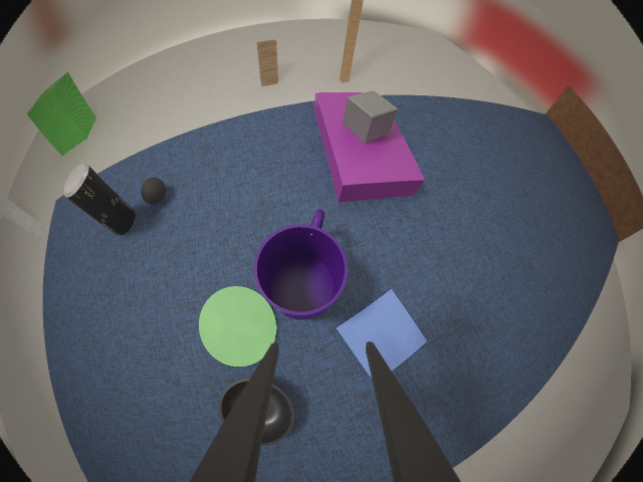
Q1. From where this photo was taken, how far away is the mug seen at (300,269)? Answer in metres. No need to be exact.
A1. 0.29

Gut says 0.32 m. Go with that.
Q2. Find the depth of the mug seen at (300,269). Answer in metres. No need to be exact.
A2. 0.29

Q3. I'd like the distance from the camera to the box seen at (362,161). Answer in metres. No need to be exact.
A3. 0.31

